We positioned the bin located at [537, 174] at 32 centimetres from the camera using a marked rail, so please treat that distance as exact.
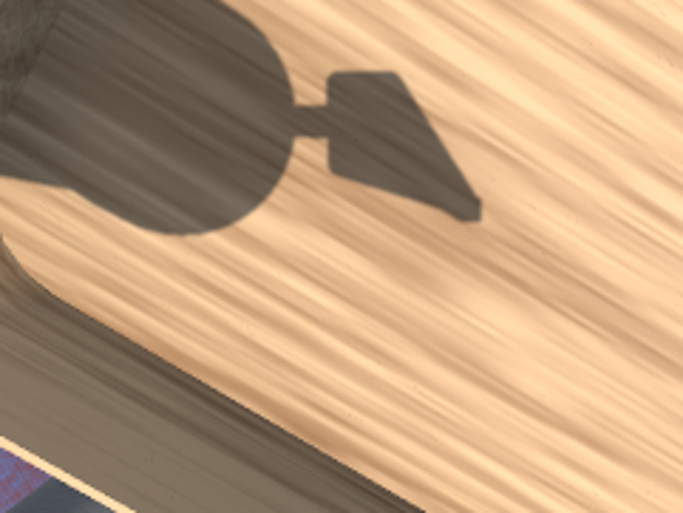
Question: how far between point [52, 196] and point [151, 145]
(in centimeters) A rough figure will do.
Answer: approx. 5 centimetres

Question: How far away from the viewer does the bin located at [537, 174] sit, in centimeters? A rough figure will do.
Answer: 32 centimetres

